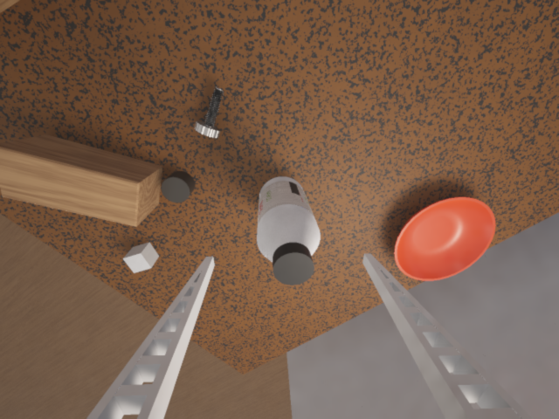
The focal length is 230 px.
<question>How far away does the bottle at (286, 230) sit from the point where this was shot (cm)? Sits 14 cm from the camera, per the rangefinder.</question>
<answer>14</answer>
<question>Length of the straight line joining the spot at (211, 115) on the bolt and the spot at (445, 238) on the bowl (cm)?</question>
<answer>26</answer>
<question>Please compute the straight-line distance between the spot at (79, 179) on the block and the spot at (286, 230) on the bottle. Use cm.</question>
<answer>15</answer>
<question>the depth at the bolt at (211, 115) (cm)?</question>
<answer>17</answer>
